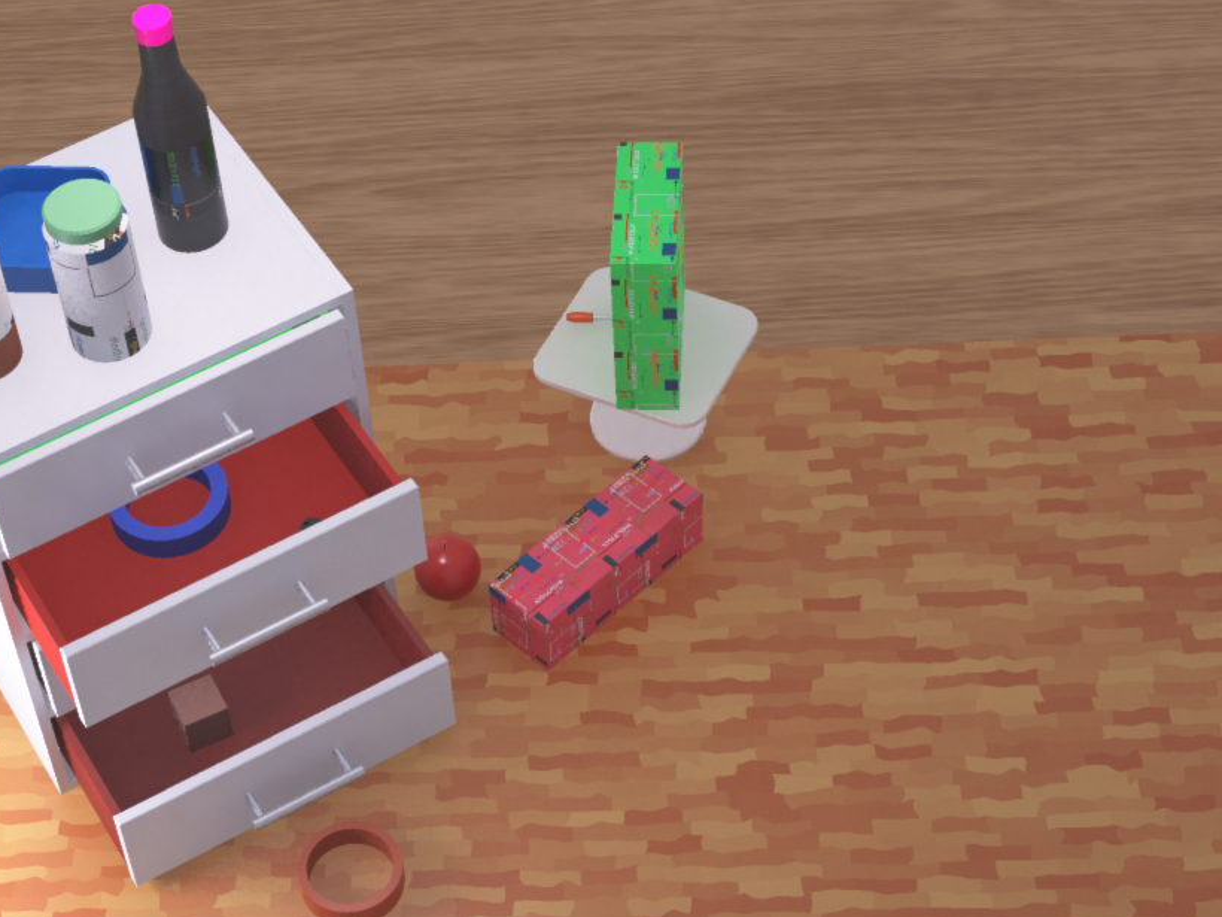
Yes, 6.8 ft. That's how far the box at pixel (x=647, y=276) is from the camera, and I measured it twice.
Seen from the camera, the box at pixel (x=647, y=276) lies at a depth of 6.8 ft.
